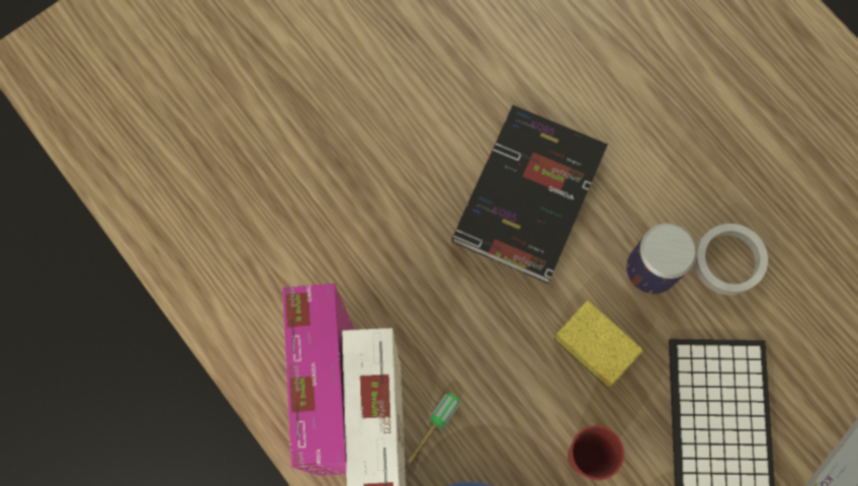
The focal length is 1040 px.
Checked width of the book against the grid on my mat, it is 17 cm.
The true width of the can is 8.1 cm.
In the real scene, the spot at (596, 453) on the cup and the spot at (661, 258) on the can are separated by 31.8 cm, point to point.
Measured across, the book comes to 17 cm.
